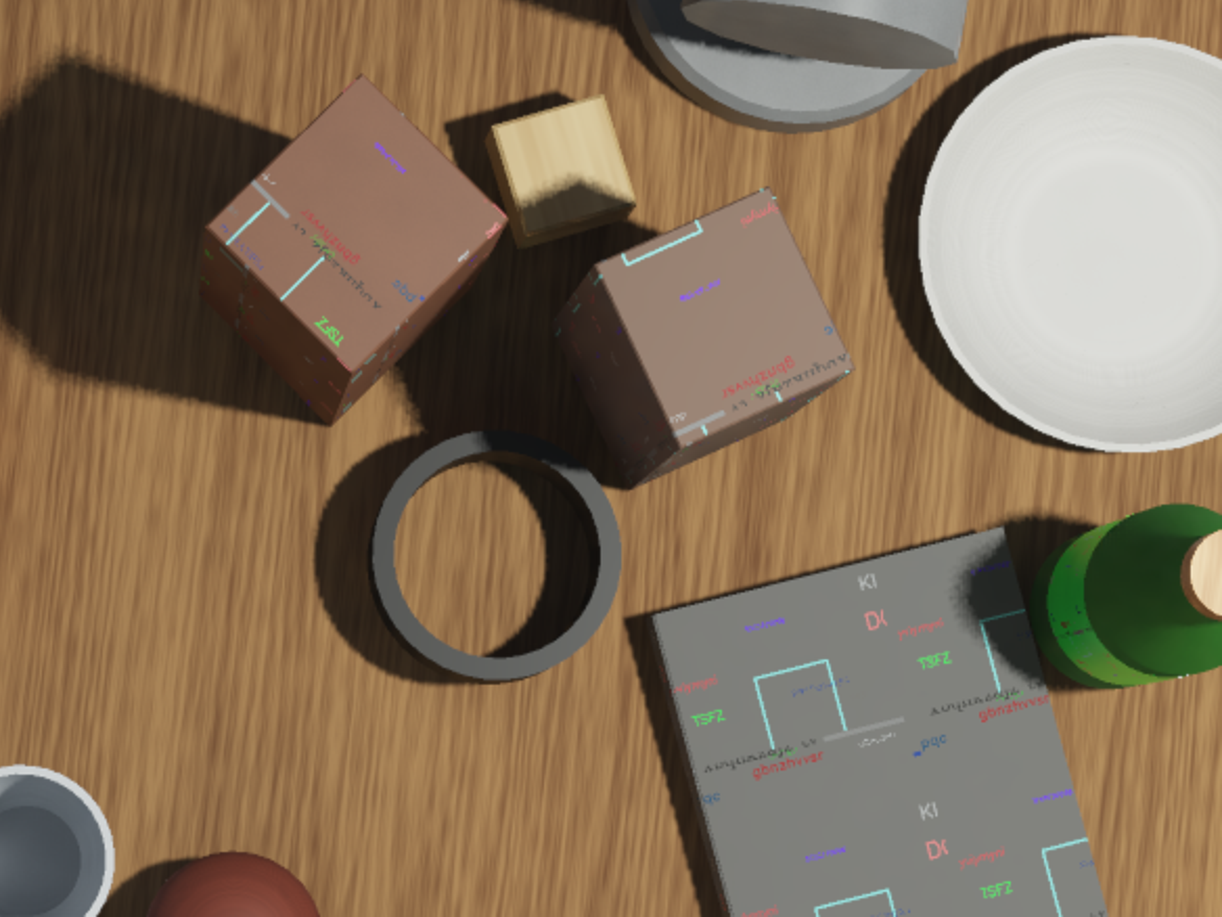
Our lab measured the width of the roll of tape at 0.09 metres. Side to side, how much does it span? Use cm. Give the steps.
Physical span ≈ 9.0 cm (given)
Answer: 9.0 cm
